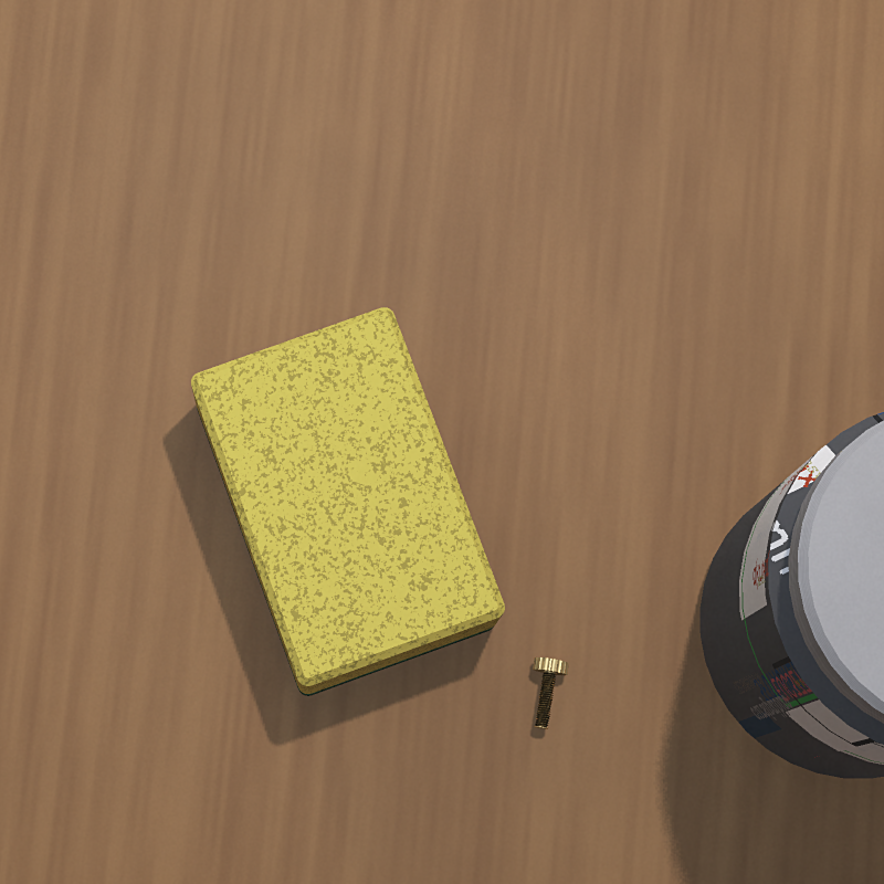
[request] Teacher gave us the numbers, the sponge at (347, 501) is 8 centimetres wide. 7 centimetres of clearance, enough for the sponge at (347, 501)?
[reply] no
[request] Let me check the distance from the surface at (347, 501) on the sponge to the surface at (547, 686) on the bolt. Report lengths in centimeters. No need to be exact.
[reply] 11
